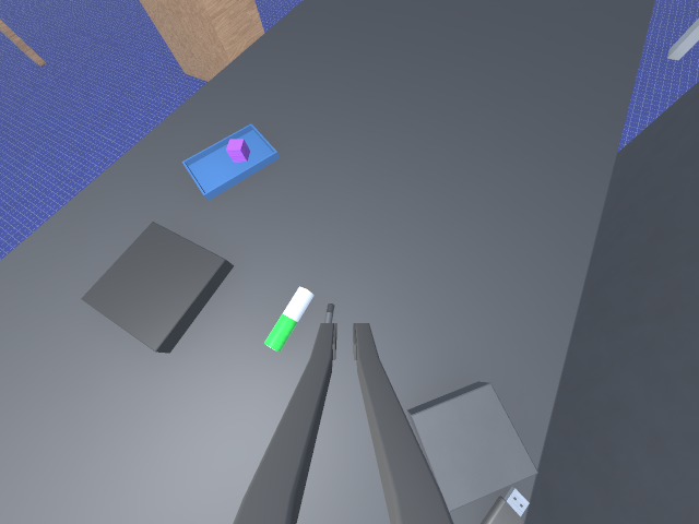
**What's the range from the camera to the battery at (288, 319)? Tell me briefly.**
9.7 in or so.

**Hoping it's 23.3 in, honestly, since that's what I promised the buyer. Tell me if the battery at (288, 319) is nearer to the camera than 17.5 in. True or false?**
True

